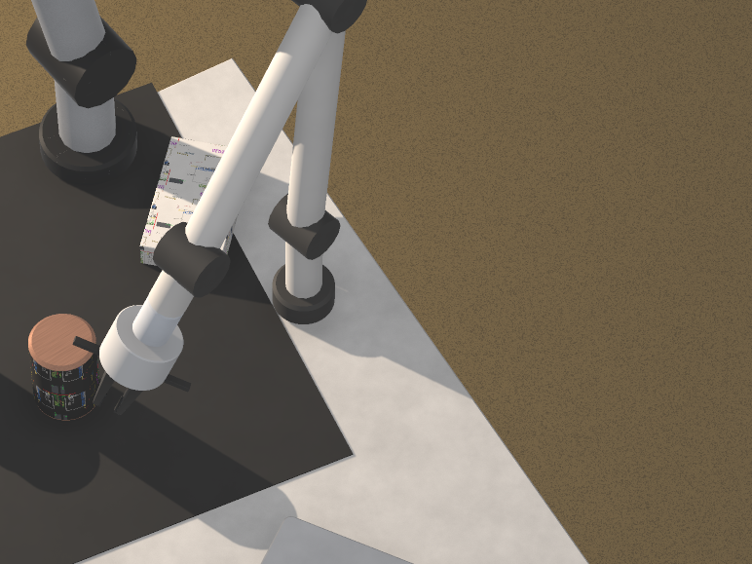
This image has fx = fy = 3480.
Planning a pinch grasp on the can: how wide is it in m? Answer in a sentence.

The width of the can is 0.07 m.

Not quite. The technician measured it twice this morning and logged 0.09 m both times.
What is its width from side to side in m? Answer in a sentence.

Width-wise, the can comes in at 0.09 m.

